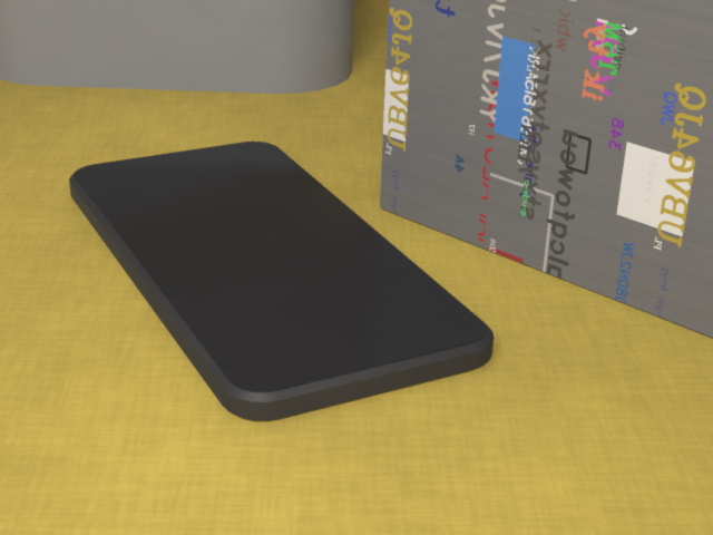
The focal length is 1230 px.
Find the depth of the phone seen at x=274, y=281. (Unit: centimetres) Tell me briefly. 33.3 centimetres, roughly.
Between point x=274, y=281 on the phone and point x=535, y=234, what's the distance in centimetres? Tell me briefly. Just about 7.9 centimetres.
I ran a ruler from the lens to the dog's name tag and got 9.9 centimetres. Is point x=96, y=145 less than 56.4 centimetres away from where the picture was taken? yes
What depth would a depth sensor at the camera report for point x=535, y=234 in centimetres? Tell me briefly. 35.8 centimetres from the camera.
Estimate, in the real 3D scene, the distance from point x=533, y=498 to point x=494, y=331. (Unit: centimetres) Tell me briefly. Around 7.2 centimetres.
